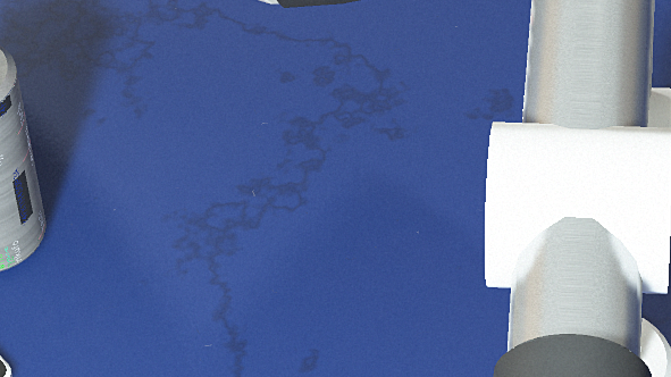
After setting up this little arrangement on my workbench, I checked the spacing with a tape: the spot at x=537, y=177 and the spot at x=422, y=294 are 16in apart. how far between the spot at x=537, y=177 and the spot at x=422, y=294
16in.

